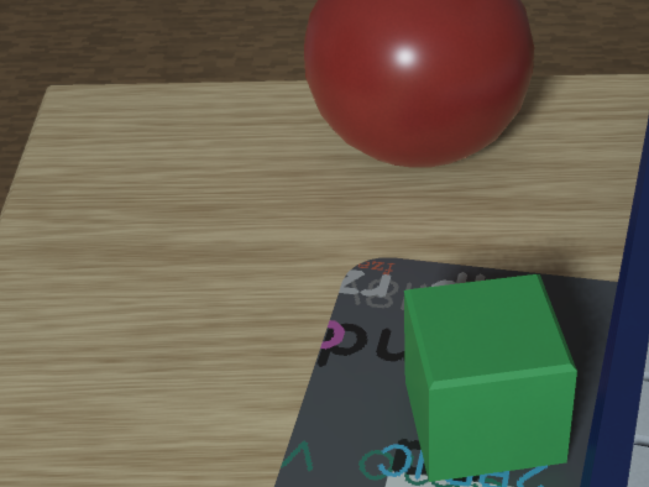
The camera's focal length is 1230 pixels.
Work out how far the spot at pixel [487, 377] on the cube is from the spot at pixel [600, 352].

58 millimetres

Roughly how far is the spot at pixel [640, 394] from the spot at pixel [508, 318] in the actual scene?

34 millimetres

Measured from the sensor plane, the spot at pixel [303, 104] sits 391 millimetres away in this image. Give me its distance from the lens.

391 millimetres

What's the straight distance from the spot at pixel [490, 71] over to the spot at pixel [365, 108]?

35 millimetres

